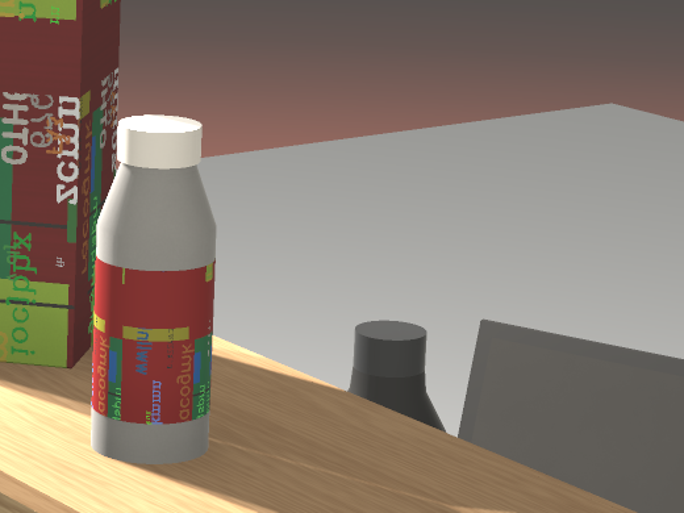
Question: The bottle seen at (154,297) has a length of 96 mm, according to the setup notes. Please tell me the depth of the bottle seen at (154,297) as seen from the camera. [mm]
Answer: 828 mm

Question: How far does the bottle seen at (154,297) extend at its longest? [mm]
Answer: 96 mm

